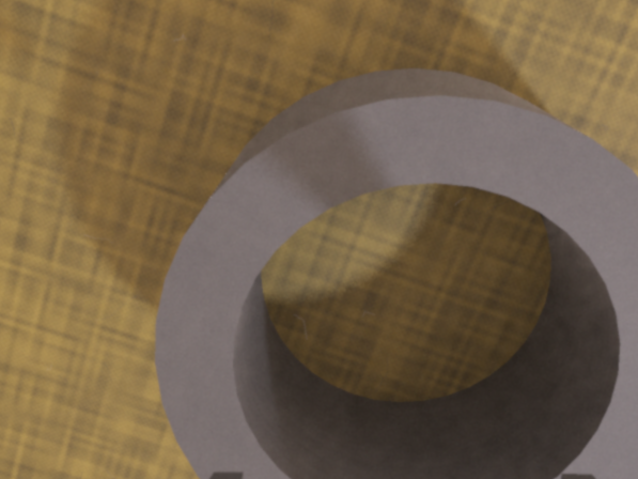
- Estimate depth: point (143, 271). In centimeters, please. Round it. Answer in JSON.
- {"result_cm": 18}
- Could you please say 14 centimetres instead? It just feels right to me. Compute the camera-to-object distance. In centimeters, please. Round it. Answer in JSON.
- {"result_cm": 18}
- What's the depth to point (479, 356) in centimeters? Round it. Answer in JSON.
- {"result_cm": 19}
